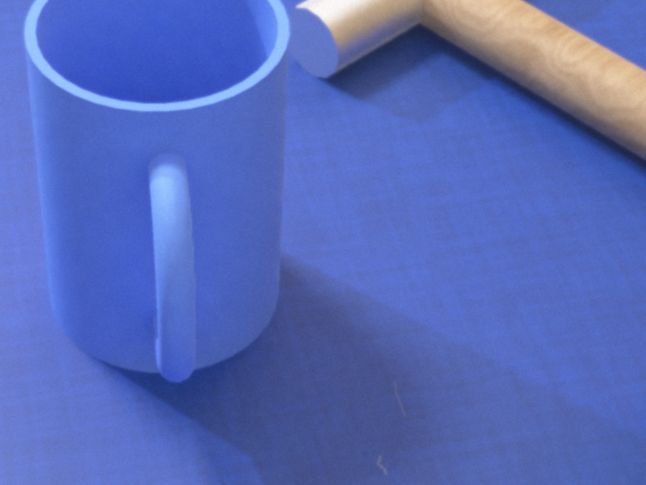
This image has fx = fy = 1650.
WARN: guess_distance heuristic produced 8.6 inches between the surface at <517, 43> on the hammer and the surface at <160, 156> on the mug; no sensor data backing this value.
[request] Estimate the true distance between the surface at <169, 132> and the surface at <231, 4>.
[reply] Around 2.5 inches, point to point.
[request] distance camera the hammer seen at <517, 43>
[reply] The camera is 22.5 inches from the hammer seen at <517, 43>.
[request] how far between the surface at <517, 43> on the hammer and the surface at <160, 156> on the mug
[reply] 7.5 inches or so.
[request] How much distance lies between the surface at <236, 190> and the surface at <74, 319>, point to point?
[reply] Somewhere around 2.8 inches.
